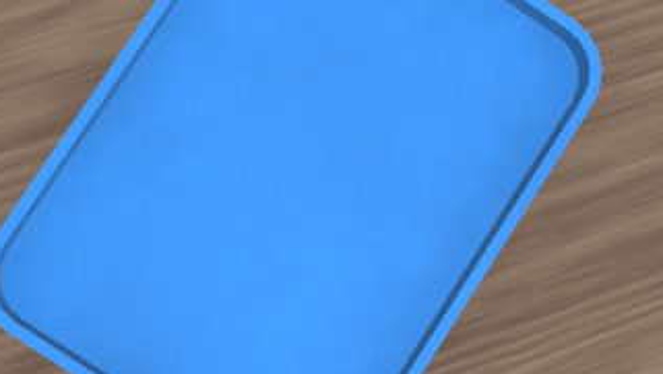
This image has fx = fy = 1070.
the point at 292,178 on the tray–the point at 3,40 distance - 87 millimetres
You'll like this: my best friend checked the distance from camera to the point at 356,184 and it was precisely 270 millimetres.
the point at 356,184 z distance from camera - 270 millimetres
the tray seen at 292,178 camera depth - 268 millimetres
